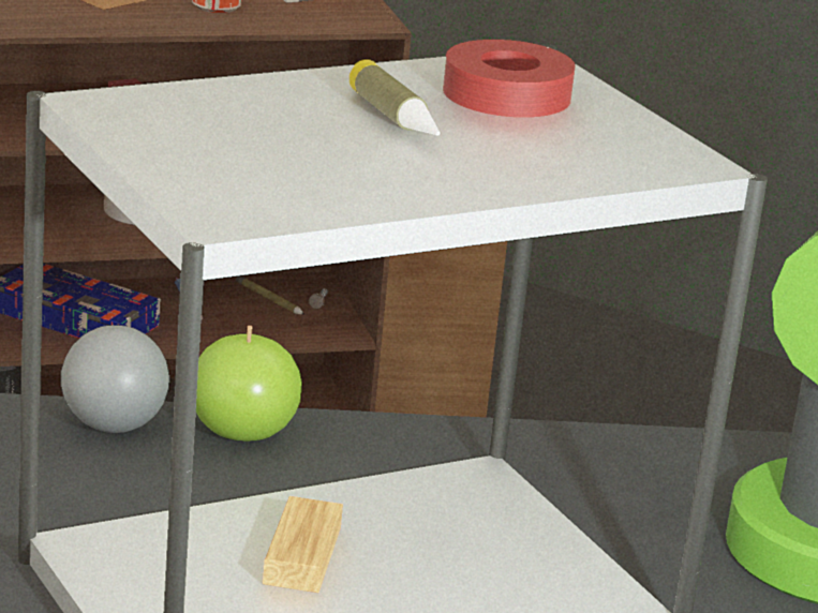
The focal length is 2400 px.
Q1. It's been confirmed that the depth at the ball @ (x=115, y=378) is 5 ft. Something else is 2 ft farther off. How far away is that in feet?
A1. 7 ft

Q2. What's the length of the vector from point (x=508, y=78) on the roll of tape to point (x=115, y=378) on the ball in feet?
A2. 1 ft

